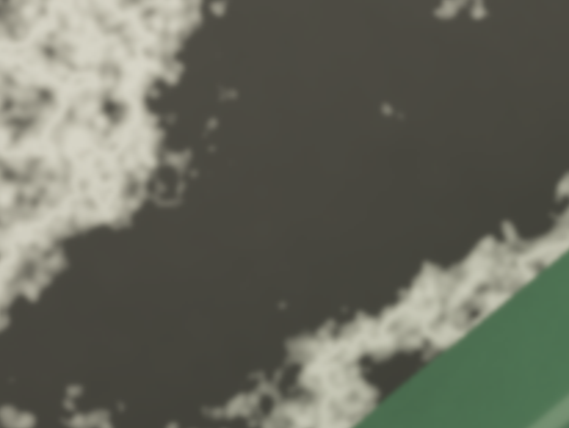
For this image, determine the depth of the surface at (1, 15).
approximately 115 mm

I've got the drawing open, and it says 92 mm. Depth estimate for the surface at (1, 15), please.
92 mm

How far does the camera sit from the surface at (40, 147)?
approximately 93 mm

